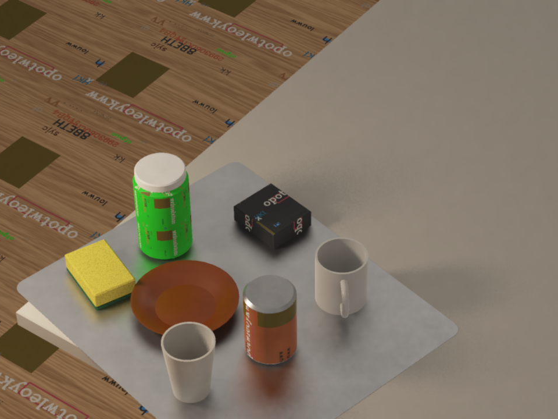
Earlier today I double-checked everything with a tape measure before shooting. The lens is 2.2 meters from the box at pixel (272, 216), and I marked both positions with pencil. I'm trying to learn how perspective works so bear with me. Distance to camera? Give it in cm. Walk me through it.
Distance ~ 220.0 cm (your figure)
Answer: 220.0 cm
